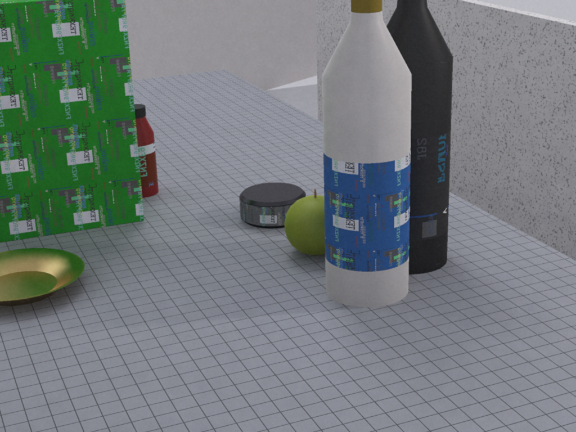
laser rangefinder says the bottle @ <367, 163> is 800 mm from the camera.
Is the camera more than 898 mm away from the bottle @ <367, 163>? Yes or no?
No
